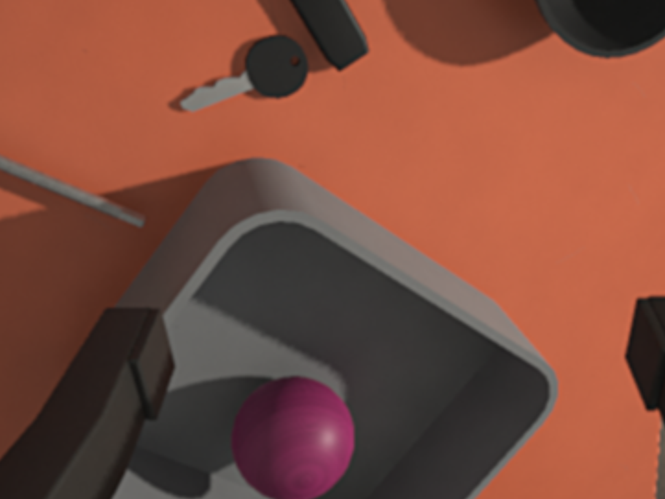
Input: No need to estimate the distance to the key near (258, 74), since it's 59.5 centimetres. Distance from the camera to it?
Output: 59.5 centimetres
